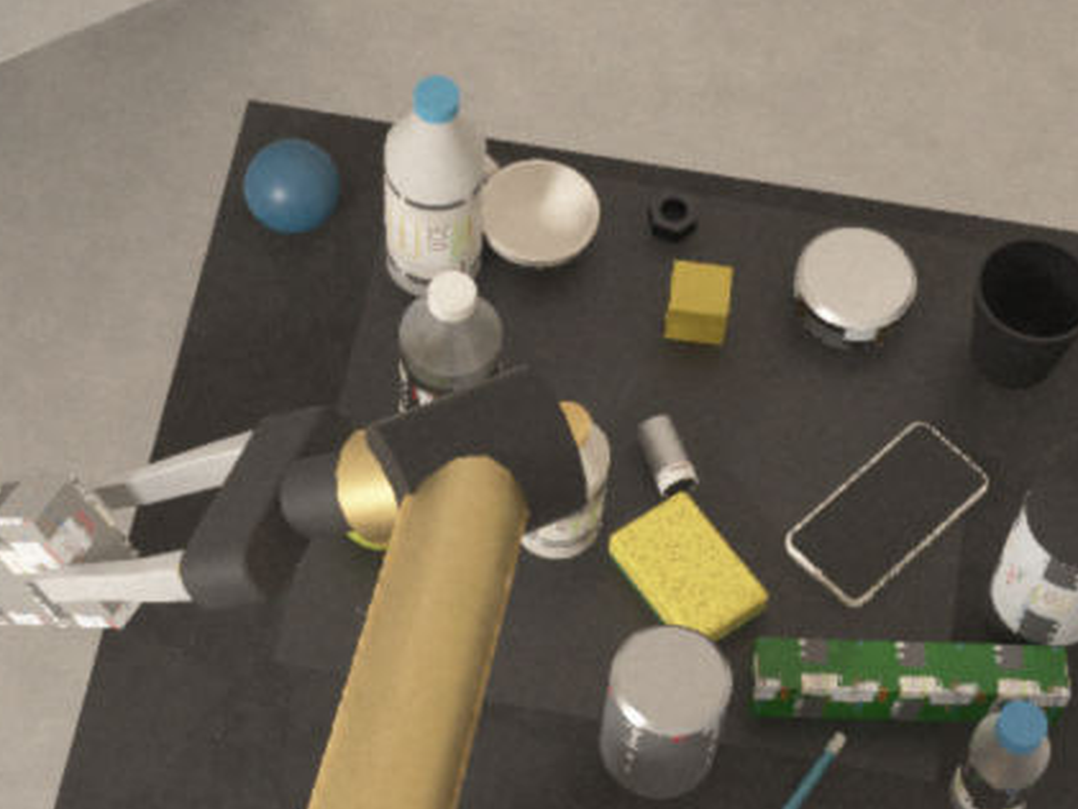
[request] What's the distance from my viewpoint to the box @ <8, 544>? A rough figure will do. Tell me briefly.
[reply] I'd estimate 158 cm.
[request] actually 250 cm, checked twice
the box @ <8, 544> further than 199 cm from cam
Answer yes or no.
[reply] yes
